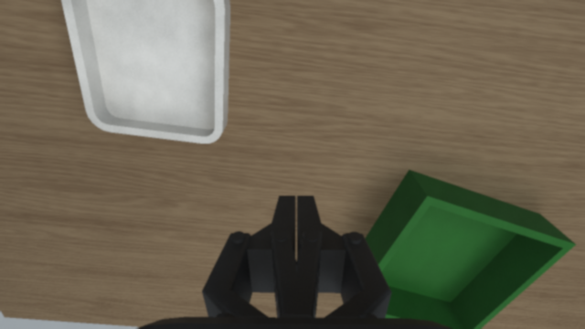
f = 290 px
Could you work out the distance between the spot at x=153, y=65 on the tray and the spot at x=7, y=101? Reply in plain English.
Roughly 12.4 cm.
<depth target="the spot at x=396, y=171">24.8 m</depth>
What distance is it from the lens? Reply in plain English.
Roughly 24.8 cm. The 24.8 m figure must have the wrong number or unit.
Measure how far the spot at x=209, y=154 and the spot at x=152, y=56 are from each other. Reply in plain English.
Approximately 8.4 cm.
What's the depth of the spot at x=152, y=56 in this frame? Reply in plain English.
Approximately 20.1 cm.
